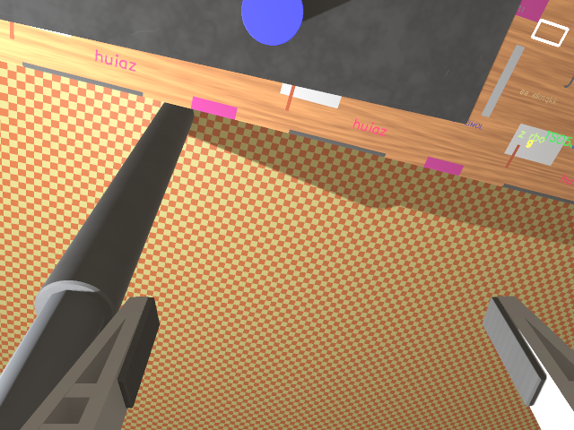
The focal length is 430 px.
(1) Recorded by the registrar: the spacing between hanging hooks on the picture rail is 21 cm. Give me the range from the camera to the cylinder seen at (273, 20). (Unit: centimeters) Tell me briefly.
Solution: Approximately 32.2 centimetres.
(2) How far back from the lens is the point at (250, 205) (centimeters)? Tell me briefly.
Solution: 133.4 centimetres from the camera.
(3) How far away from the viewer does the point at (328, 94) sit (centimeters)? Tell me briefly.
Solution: About 41.7 centimetres from the camera.
